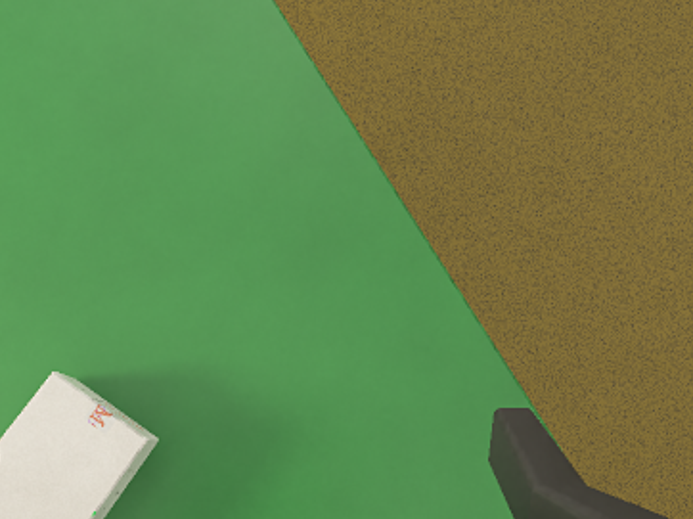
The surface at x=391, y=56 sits 1.382 metres from the camera.
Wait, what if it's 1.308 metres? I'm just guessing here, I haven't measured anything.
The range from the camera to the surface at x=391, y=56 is 1.382 metres.
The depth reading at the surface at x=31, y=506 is 0.223 metres.
